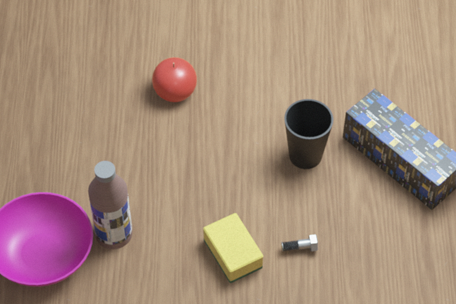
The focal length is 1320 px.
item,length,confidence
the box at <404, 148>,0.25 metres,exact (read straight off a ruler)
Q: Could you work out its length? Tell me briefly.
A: From what you told me, 0.25 metres.
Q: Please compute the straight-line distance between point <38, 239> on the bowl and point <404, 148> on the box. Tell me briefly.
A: It comes to 0.7 metres.
